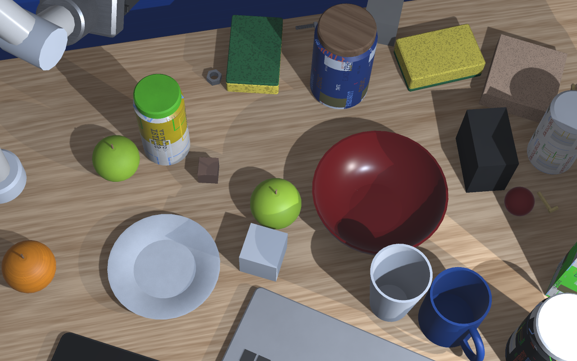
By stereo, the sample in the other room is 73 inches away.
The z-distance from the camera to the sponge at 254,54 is 51.3 inches.
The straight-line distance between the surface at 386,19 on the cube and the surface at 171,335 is 21.2 inches.
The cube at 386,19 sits 51.6 inches from the camera.
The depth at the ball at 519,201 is 47.4 inches.
